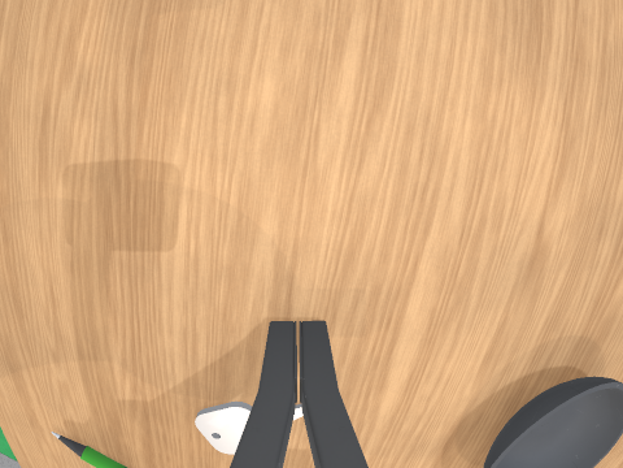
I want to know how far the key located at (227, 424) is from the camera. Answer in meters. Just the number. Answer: 0.135
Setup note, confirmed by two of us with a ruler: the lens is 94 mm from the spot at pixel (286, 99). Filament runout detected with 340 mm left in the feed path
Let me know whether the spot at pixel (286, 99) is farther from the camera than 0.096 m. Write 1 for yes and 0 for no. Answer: 0
